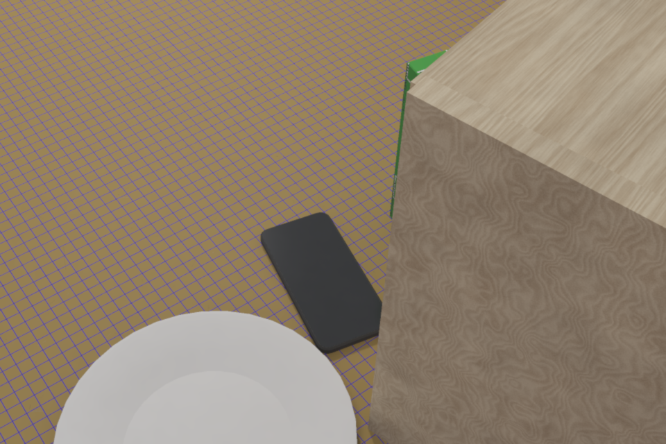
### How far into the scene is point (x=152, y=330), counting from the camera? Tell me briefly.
About 724 millimeters from the camera.

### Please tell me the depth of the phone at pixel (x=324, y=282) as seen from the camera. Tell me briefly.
About 776 millimeters.

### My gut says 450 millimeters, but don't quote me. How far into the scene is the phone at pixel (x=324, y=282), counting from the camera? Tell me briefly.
Looks like 776 millimeters.

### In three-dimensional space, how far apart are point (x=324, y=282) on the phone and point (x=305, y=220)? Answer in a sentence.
It's about 74 millimeters.

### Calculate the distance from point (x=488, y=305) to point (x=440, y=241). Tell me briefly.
Just about 46 millimeters.

